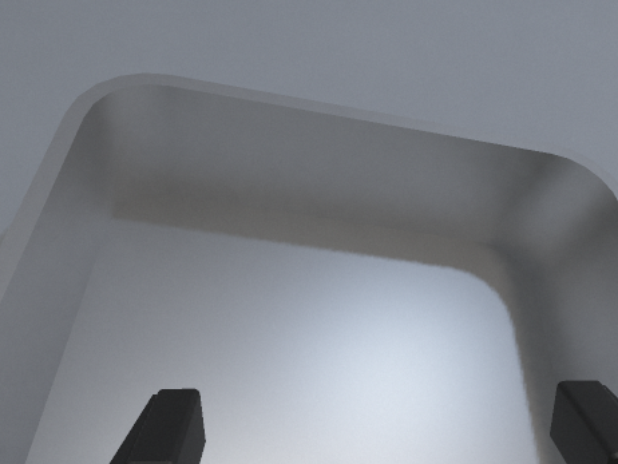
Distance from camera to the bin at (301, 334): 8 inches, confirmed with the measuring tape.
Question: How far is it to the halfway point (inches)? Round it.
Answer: 4 inches.

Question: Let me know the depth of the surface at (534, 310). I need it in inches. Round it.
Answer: Roughly 9 inches.

